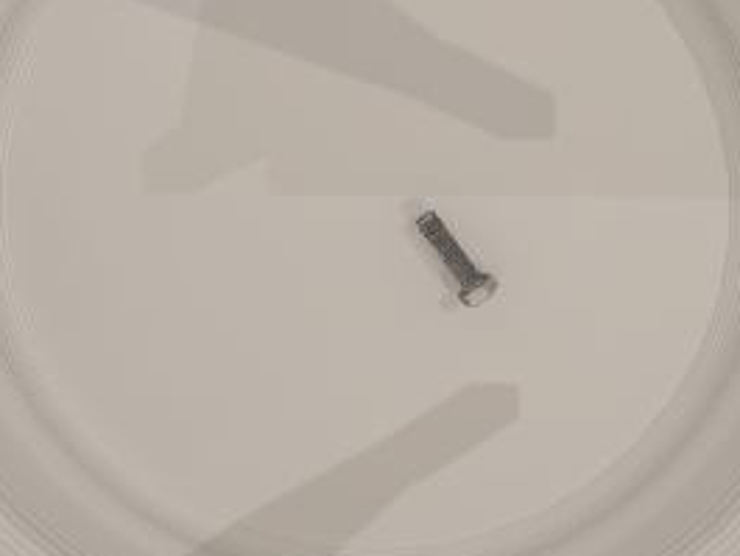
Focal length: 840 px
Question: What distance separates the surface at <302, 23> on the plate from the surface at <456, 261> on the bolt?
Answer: 48 mm.

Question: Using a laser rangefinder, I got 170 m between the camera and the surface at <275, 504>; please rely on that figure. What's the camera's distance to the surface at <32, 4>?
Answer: 140 mm.

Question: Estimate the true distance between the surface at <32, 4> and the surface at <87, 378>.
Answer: 67 mm.

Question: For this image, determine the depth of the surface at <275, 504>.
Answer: It looks closer to 170 mm, so I'd double-check that 170 m.

